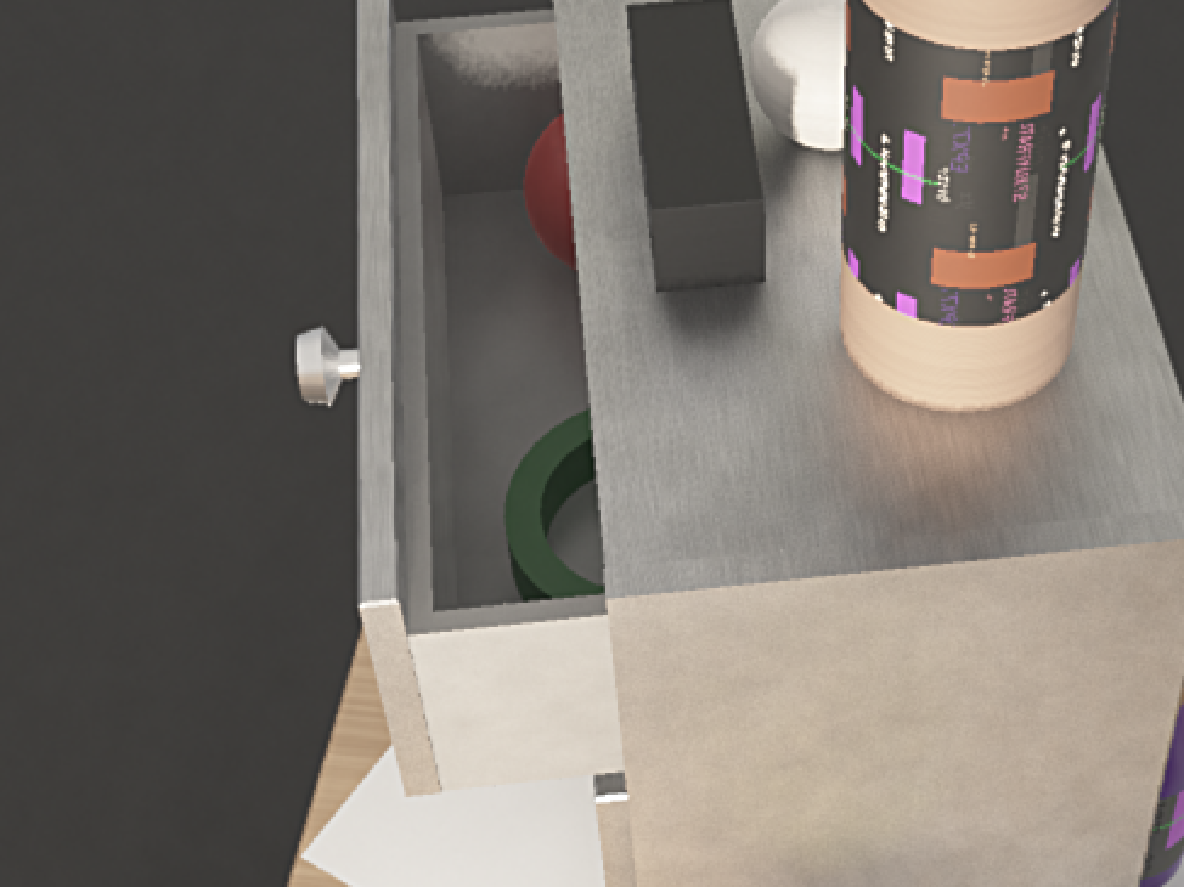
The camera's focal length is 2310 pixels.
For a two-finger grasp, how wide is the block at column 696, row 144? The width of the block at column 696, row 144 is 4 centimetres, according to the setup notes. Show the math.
Physical size = 4.0 cm (your figure)
There's nothing to calculate: the width is 4.0 cm.
